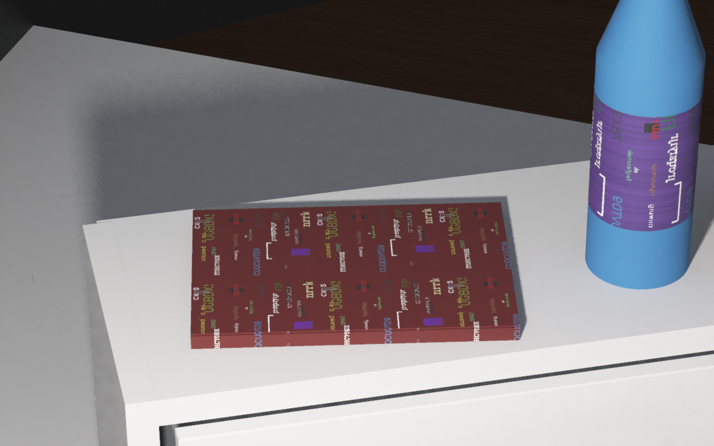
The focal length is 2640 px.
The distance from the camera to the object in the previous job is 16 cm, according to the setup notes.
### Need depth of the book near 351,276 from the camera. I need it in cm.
150 cm

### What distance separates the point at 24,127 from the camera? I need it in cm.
220 cm

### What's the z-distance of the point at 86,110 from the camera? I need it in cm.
222 cm

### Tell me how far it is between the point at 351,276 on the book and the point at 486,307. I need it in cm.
8 cm

